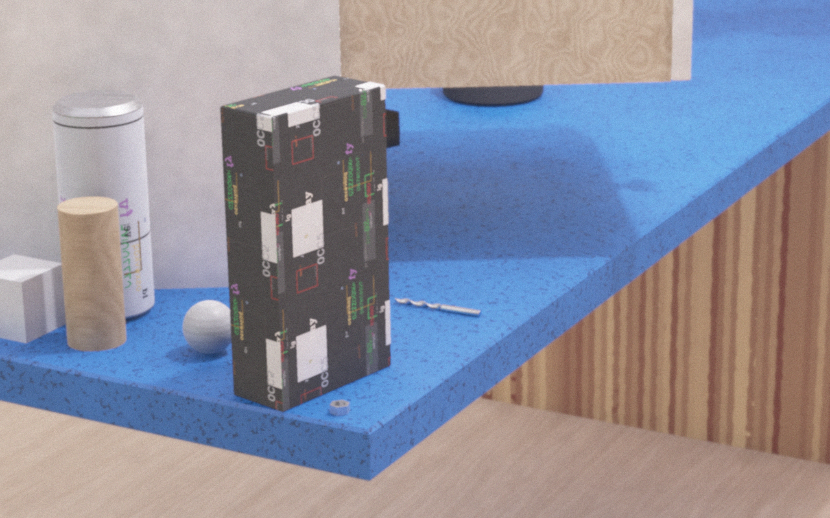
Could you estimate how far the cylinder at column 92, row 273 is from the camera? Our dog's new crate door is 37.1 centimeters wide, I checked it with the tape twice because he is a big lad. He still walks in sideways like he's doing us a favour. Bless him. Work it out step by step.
Actual size ≈ 9.0 cm
Edges: (86, 196), (97, 351)
Size in the image = √((97 - 86)² + (351 - 196)²) = 155 px
Focal length ≈ 2030 px
Depth = focal length × actual size / size in the image = 2030 × 9.0 / 155 = 117.9 cm
